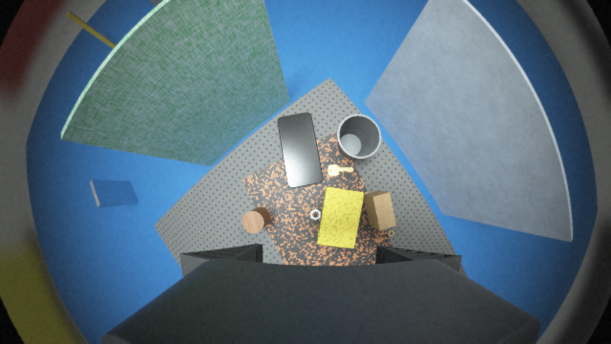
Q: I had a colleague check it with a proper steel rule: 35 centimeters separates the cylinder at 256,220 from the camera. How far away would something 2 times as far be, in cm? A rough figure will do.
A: It works out to 70 centimeters.
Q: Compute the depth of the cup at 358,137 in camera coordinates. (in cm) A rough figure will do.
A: 41 centimeters from the camera.
